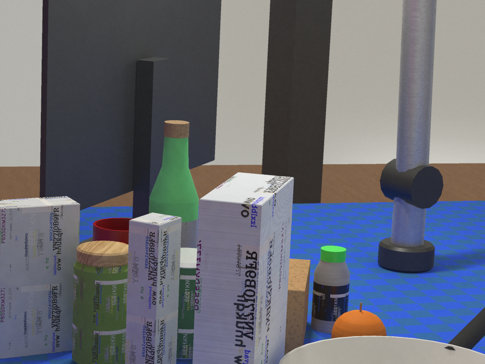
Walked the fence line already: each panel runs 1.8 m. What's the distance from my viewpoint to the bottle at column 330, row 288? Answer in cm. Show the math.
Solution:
Actual size ≈ 4.2 cm
Endpoints: (313, 288), (348, 290)
Size in pixels = √((348 − 313)² + (290 − 288)²) = 35 px
Focal length ≈ 1270 px
Distance from the camera = focal length × actual size ÷ size in pixels = 1270 × 4.2 ÷ 35 = 152.4 cm
